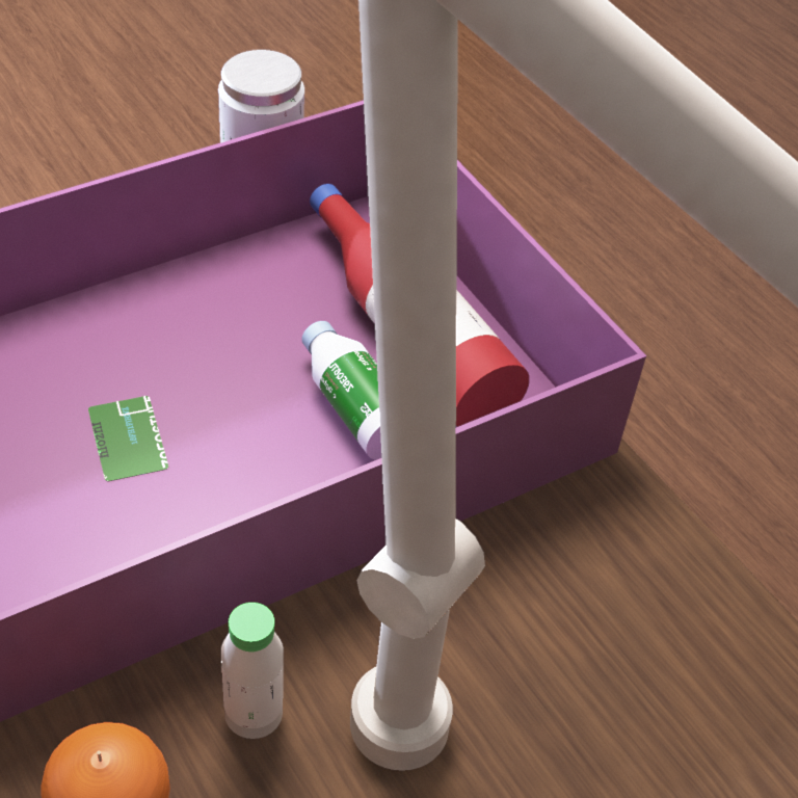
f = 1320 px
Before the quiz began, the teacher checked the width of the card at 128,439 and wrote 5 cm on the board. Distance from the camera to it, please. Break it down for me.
Real span ~ 5.0 cm (as stated)
Edge pixels: (96, 445), (158, 431)
Span in pixels = sqrt((158 - 96)**2 + (445 - 431)**2) = 64 px
Depth = focal length * real span / span in pixels = 1320 * 5.0 / 64 = 103.1 cm
